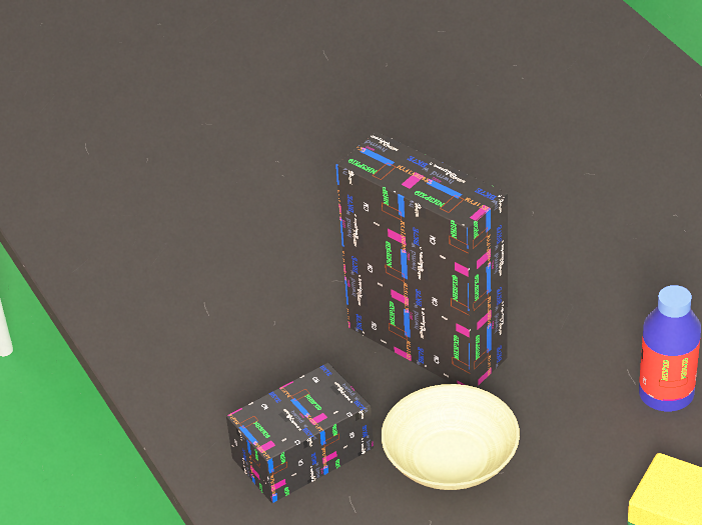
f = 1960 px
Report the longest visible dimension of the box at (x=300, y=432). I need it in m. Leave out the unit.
0.14

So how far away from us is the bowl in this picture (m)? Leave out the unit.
1.91

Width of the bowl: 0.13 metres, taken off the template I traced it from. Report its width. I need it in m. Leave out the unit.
0.13

